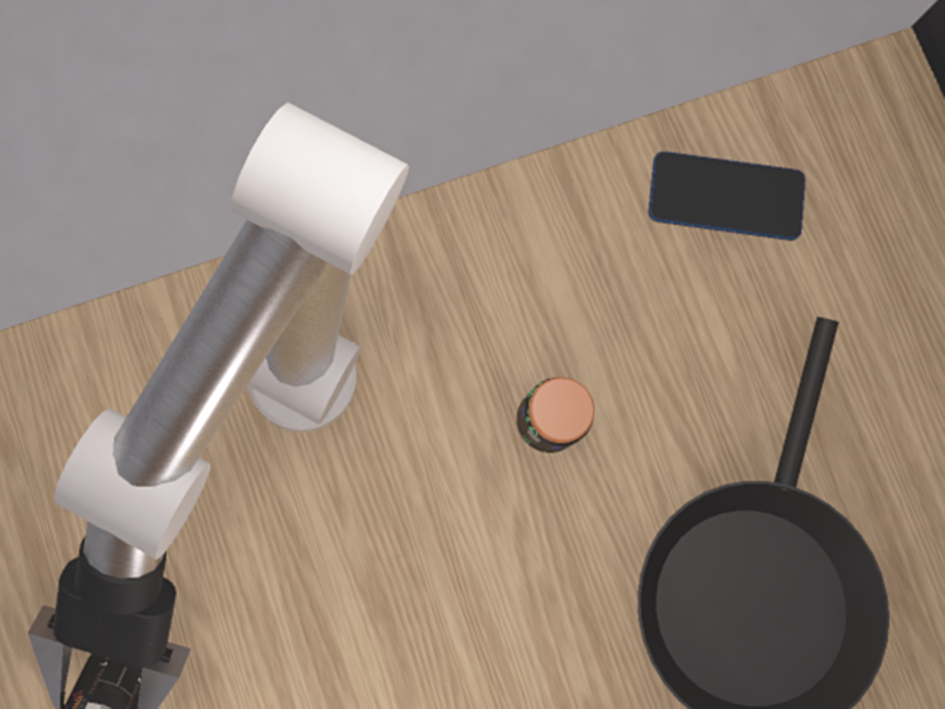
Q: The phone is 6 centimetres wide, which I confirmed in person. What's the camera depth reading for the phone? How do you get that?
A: True size = 6.0 cm (given)
Opposite edges: (722, 230), (732, 162)
Size in pixels = √((732 - 722)² + (230 - 162)²) = 69 px
Focal length ≈ 1360 px
Distance = focal length × true size / size in pixels = 1360 × 6.0 / 69 = 118.3 cm
